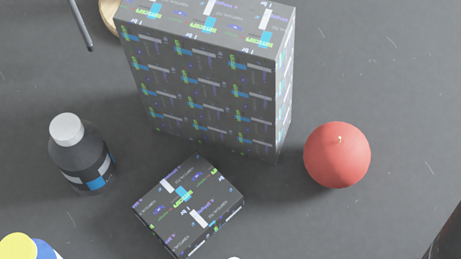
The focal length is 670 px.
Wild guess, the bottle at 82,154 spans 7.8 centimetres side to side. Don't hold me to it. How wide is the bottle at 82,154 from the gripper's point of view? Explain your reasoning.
Distance from the camera ≈ 67.1 cm
Opposite edges: (57, 166), (104, 140)
Span in the image = √((104 − 57)² + (166 − 140)²) = 54 px
True span = distance from the camera × span in the image / focal length = 67.1 × 54 / 670 = 5.4 cm
